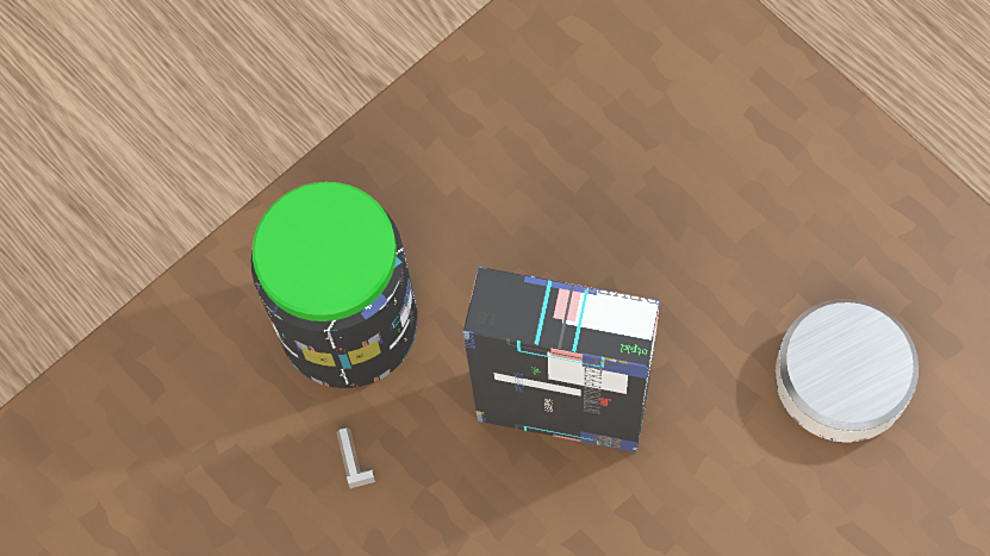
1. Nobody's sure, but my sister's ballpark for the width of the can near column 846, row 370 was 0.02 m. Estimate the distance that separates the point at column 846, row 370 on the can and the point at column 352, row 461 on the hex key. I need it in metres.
0.309 m
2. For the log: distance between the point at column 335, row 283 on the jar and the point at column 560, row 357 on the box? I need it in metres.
0.141 m
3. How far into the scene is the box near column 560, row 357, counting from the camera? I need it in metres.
1.019 m
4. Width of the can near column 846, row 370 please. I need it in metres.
0.083 m
